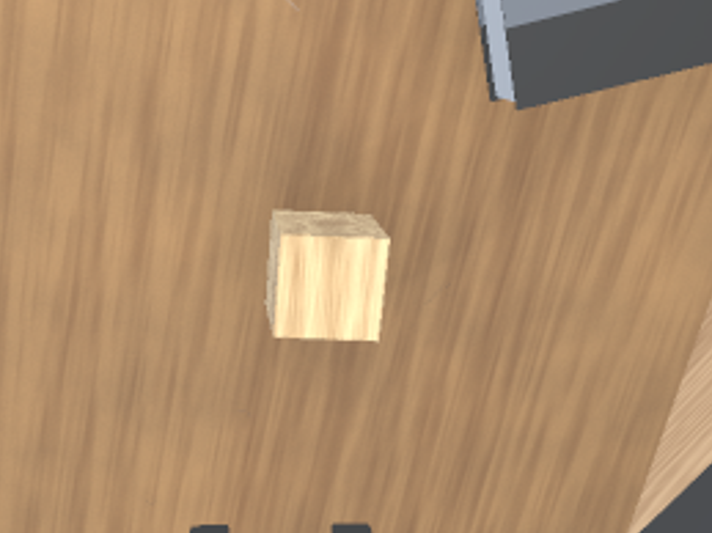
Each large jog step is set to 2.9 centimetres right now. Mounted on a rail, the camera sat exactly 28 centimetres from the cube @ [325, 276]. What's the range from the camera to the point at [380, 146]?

Approximately 30.7 centimetres

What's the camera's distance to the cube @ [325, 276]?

28 centimetres

